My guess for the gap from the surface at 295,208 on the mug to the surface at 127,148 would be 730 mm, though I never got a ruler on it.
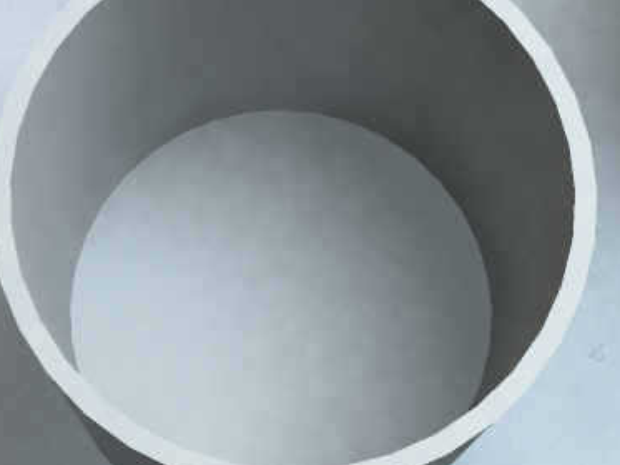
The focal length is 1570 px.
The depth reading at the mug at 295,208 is 297 mm.
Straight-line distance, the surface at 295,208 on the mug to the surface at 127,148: 34 mm.
